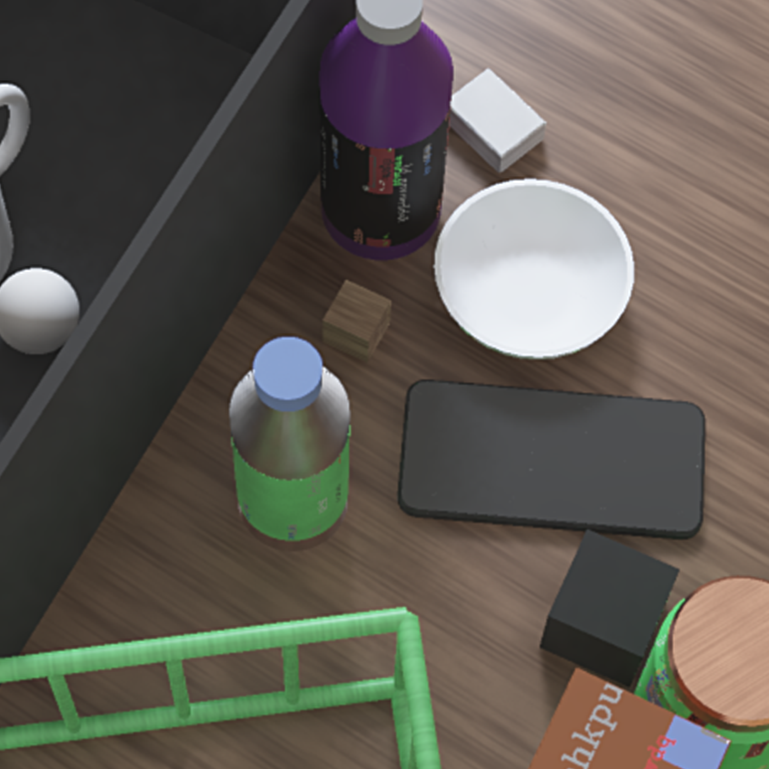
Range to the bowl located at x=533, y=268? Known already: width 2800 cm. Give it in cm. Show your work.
2800 cm can't be right, so I'll go by the picture.
Actual size: about 10.1 cm
Opposite edges: (435, 269), (633, 269)
Size in pixels = 633 - 435 = 198 px
Focal length: about 2250 px
Depth = focal length * actual size / size in pixels = 2250 * 10.1 / 198 = 114.8 cm
